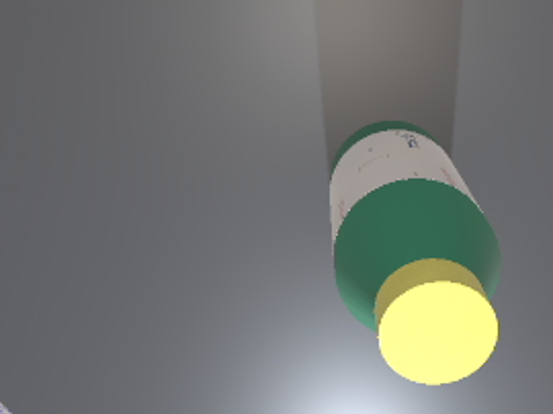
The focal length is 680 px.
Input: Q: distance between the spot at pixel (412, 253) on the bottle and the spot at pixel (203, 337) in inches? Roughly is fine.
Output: About 6 in
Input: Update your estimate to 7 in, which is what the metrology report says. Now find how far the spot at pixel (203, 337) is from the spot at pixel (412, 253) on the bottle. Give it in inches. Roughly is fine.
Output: 7 in
